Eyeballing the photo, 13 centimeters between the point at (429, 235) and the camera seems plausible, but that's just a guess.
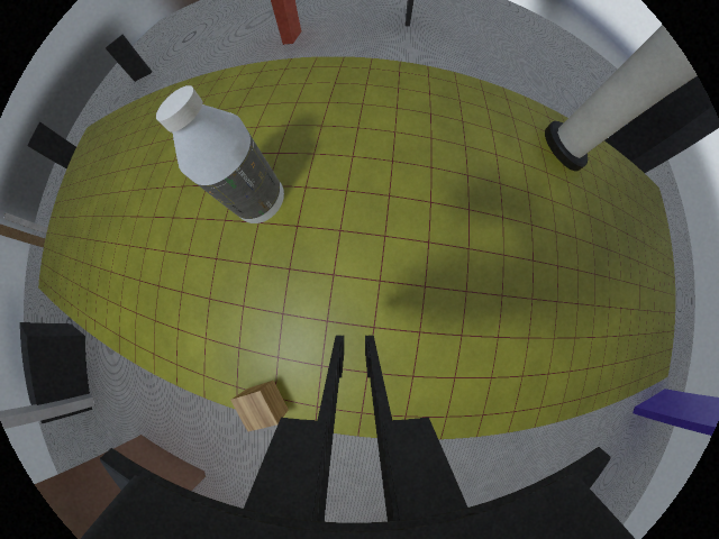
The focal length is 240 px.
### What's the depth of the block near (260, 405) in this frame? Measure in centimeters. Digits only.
18.4

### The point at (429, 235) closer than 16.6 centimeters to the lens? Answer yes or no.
No.

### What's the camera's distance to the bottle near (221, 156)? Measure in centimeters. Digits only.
13.5

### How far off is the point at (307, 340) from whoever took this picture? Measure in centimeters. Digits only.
22.8

